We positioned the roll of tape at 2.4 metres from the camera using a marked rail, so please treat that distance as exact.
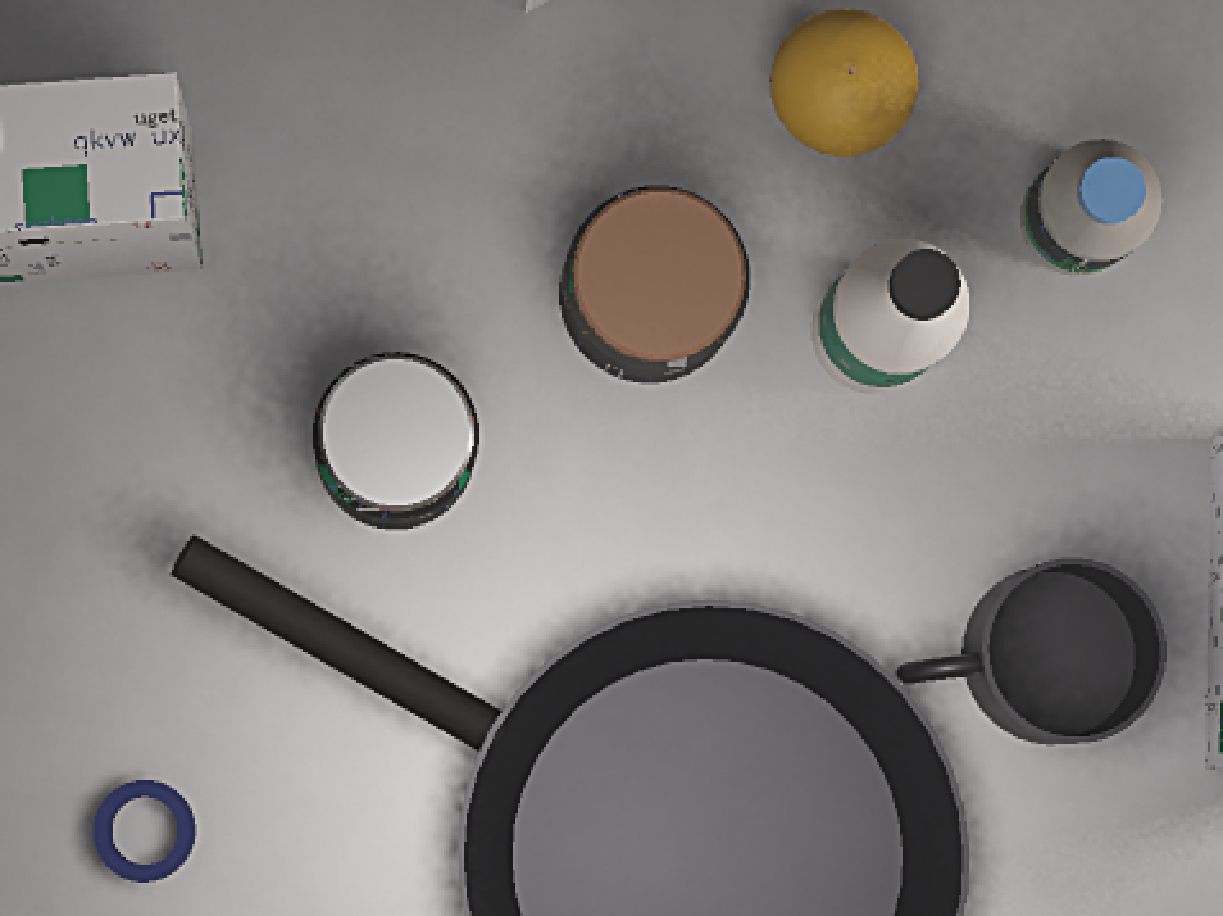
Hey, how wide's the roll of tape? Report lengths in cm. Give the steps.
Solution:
Depth = 240.0 cm (given)
Edges: (93, 831), (193, 831)
Size in the image = 193 - 93 = 100 px
Focal length ~ 4860 px
True size = depth * size in the image / focal length = 240.0 * 100 / 4860 = 4.9 cm
